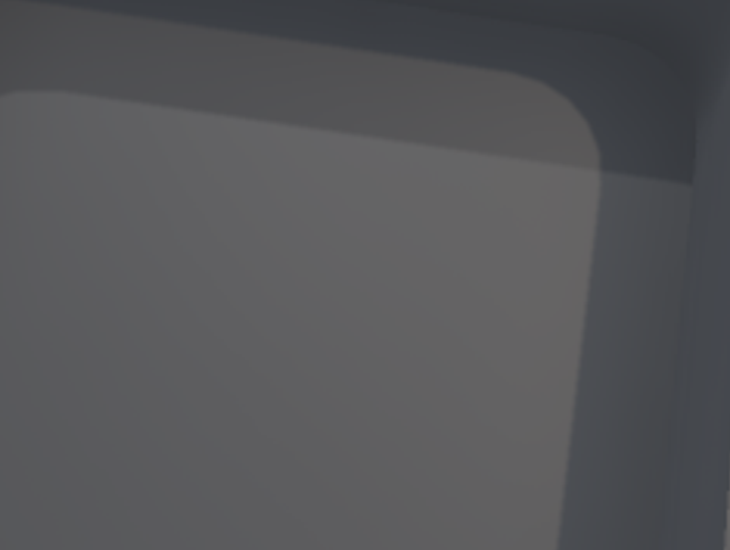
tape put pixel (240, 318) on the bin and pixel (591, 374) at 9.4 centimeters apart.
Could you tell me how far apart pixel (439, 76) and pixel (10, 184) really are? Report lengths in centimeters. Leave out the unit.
12
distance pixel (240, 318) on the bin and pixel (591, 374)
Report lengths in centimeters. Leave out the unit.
9.4
